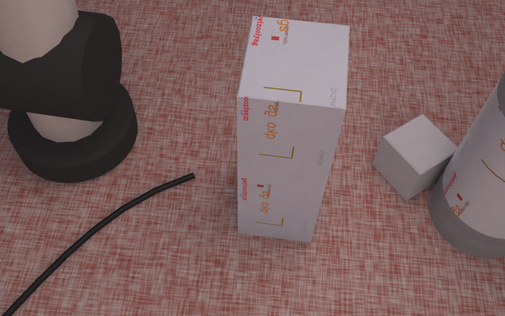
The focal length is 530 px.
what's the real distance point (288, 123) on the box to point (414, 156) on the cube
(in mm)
Approx. 178 mm
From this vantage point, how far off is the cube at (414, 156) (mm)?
Approx. 458 mm
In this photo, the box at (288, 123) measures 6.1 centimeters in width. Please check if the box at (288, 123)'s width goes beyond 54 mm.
Yes
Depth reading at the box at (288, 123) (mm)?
Approx. 311 mm
